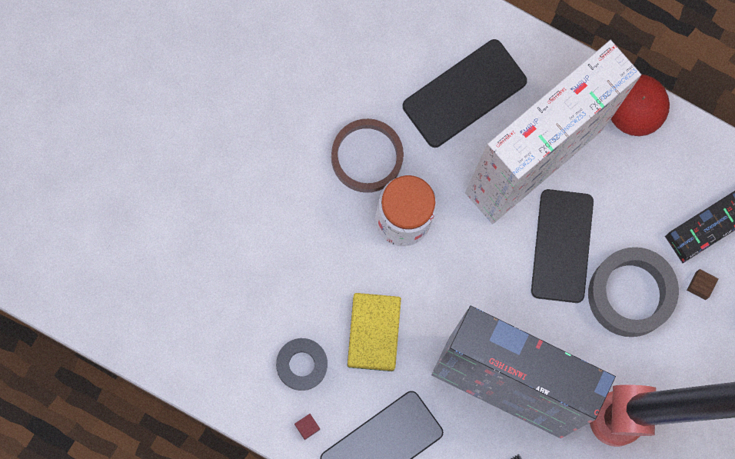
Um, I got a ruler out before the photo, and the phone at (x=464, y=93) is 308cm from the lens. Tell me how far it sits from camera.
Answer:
The camera is 308cm from the phone at (x=464, y=93).
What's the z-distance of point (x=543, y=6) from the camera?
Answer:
That's 381cm.
